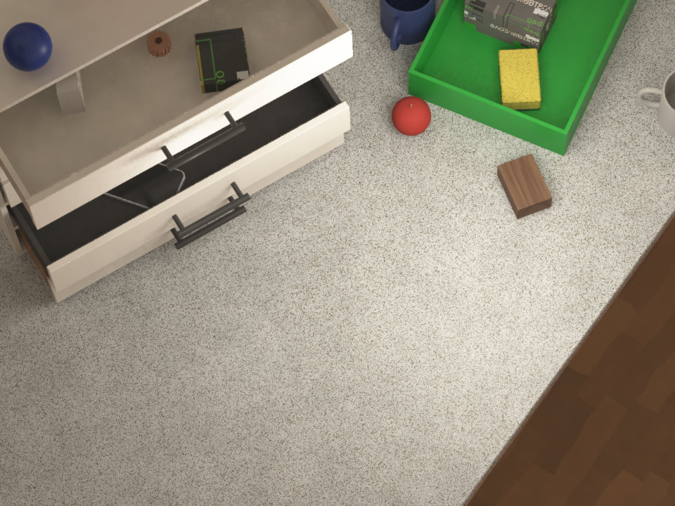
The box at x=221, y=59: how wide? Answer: around 0.07 meters
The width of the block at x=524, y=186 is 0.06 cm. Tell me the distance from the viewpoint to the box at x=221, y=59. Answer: around 3.47 meters
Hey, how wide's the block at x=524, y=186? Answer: That 0.06 cm doesn't fit this picture. I'd estimate 0.06 meters.
